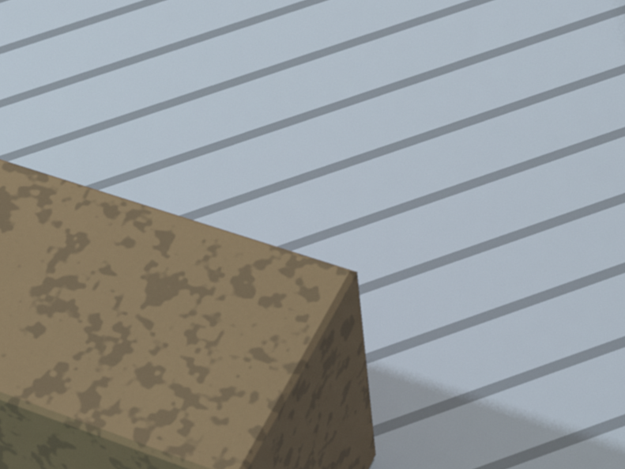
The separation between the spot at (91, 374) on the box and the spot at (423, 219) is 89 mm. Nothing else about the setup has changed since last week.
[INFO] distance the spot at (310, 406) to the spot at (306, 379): 6 mm.
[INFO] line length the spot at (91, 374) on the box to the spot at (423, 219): 89 mm.
